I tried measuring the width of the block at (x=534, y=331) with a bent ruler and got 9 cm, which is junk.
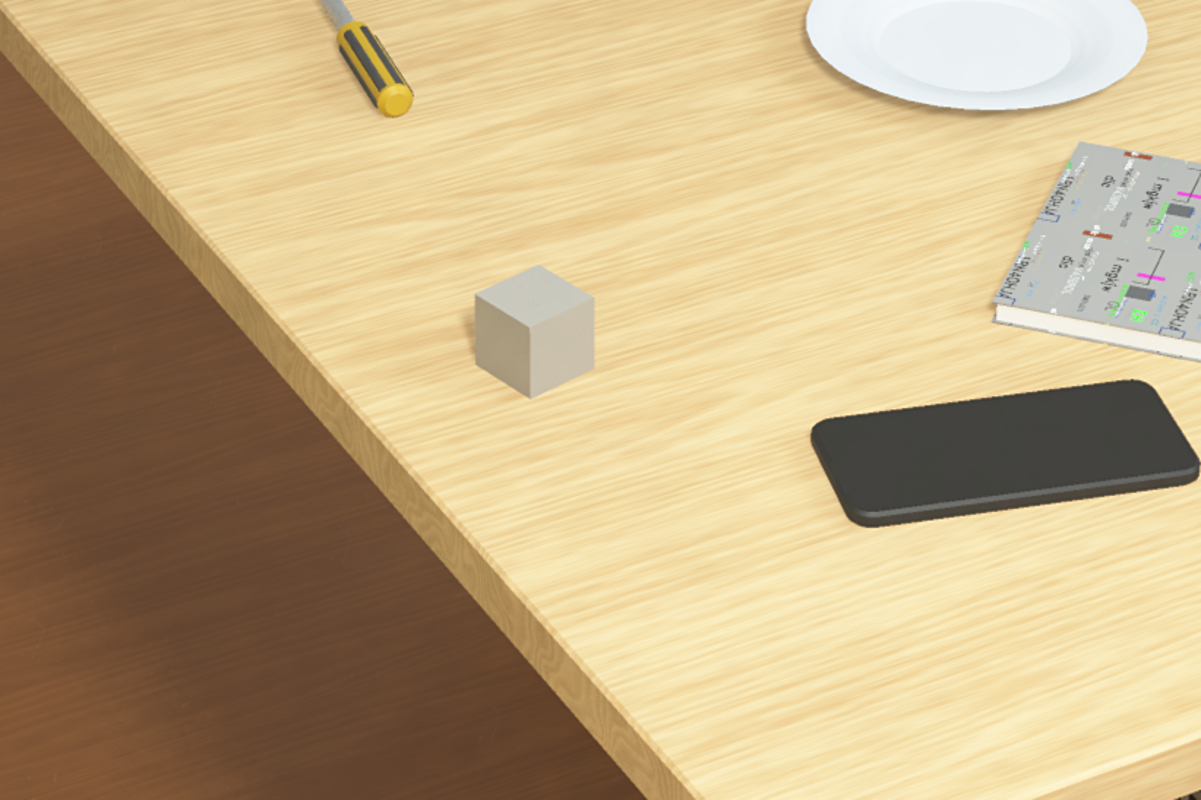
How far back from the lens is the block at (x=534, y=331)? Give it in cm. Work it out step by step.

True size ≈ 5.0 cm
Endpoints: (476, 331), (593, 331)
Apparent size = 593 − 476 = 117 px
Focal length ≈ 3990 px
Depth = focal length × true size / apparent size = 3990 × 5.0 / 117 = 170.5 cm
